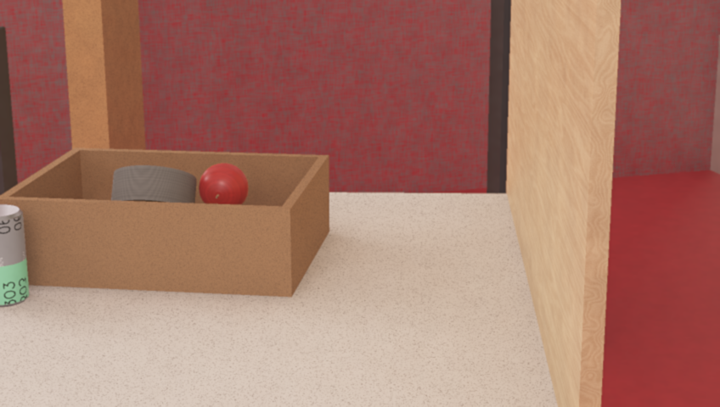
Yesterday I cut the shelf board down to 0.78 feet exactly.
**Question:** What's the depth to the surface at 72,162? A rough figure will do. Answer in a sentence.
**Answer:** The surface at 72,162 has a depth from the camera of 6 feet.

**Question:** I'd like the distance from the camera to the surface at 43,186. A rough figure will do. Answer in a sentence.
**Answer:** Along the camera's viewing axis, the surface at 43,186 is 6 feet out.

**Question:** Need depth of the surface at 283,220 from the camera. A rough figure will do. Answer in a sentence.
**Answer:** Seen from the camera, the surface at 283,220 lies at a depth of 5 feet.

